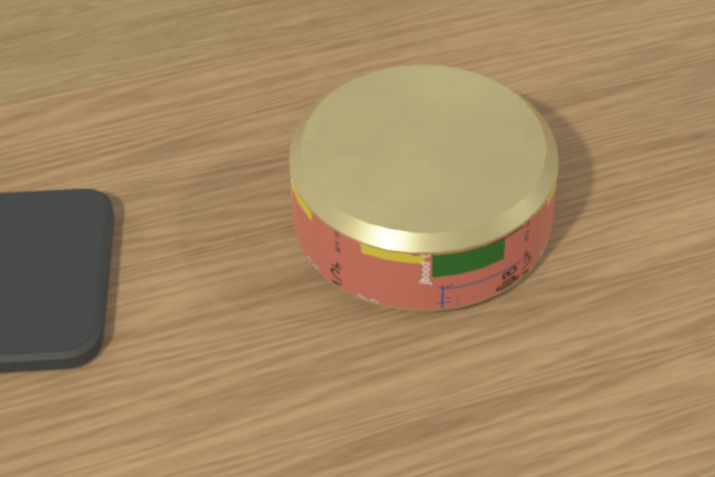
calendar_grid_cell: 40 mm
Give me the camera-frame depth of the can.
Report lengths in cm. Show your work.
Real size ≈ 8.1 cm
Edge pixels: (291, 187), (555, 187)
Apparent size = 555 - 291 = 264 px
Focal length ≈ 1430 px
Distance = focal length * real size / apparent size = 1430 * 8.1 / 264 = 43.9 cm
